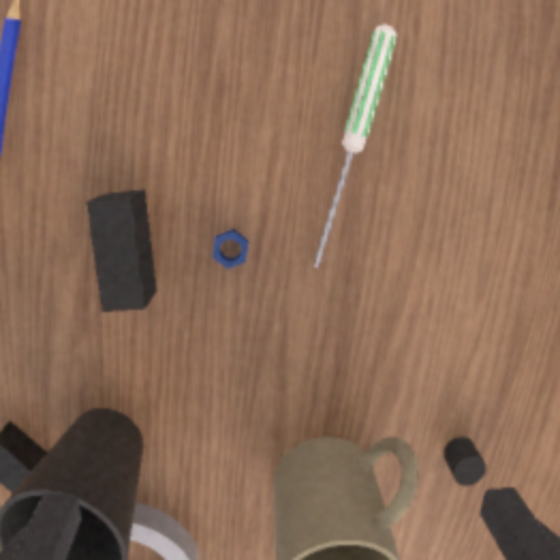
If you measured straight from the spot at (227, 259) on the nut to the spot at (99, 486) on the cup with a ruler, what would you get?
5.7 inches
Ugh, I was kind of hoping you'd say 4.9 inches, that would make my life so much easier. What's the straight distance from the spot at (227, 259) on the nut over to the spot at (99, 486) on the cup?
5.7 inches
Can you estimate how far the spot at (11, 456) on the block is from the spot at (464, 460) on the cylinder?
11.7 inches
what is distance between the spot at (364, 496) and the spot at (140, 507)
6.5 inches
